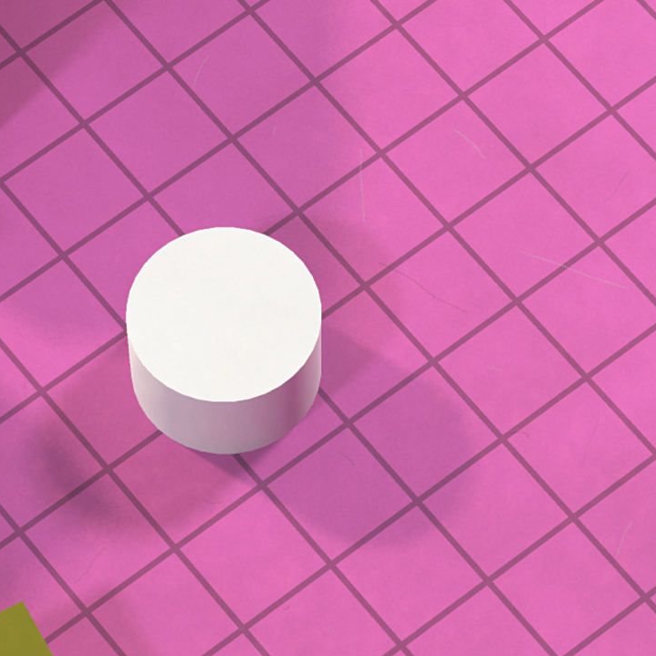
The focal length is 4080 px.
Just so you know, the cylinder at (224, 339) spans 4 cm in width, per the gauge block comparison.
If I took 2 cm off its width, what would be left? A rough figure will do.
2 cm
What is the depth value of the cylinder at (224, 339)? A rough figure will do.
85 cm
